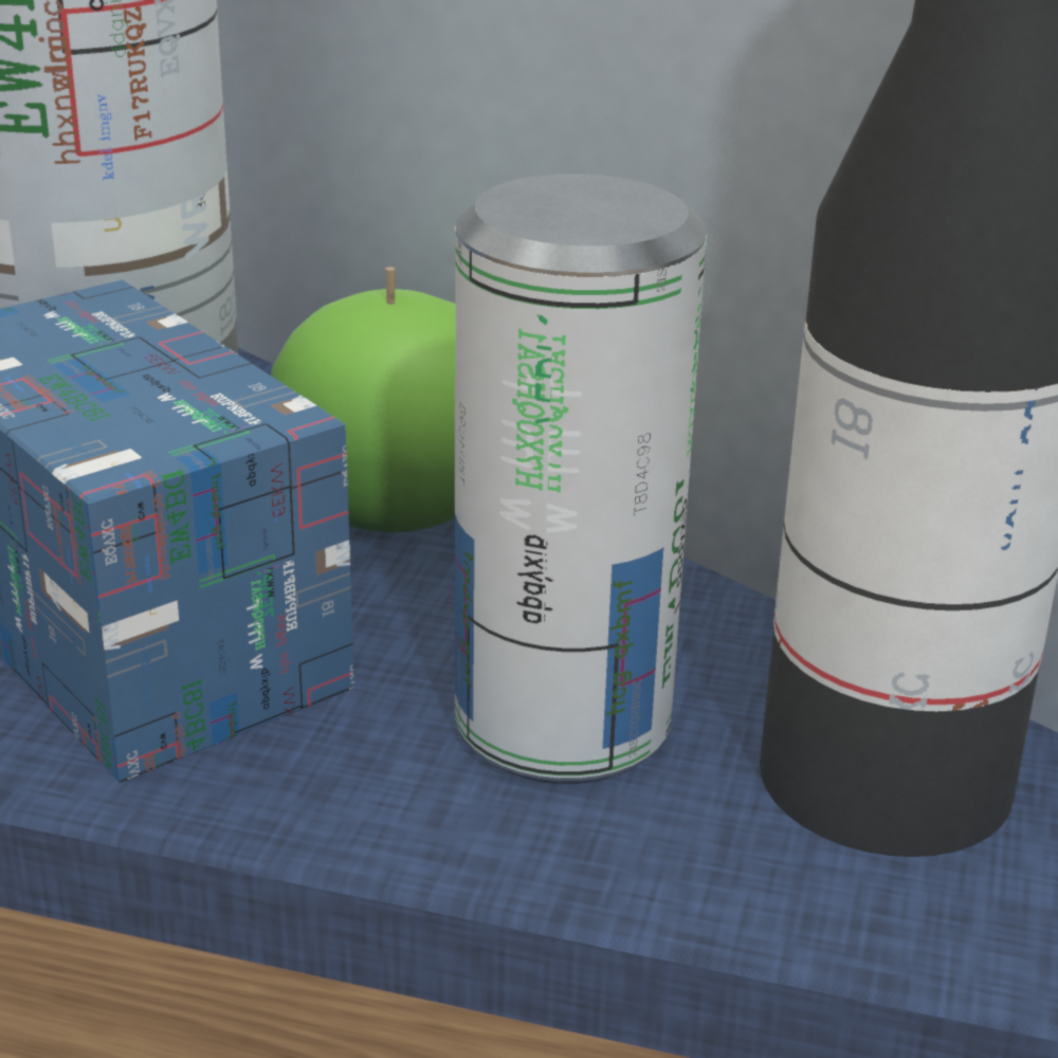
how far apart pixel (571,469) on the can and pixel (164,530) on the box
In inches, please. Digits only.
3.7
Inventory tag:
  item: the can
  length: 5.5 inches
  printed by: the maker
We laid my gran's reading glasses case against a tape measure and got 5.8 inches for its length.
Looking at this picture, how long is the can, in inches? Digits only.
5.5
